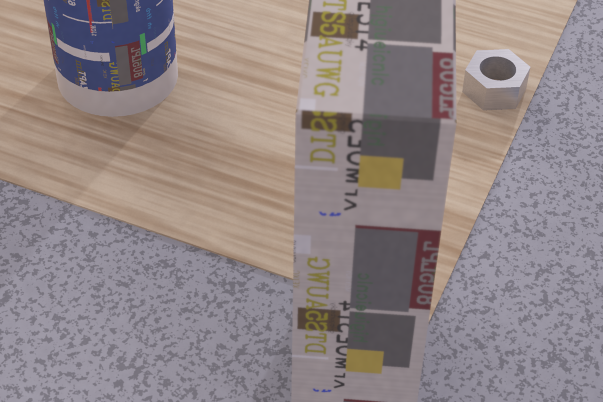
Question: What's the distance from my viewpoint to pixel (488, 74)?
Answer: 59 cm

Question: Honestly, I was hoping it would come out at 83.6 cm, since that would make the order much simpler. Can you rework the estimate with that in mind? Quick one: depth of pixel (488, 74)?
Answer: 59 cm

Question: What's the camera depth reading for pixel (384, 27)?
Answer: 34.2 cm

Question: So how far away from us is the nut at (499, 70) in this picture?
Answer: 58.8 cm

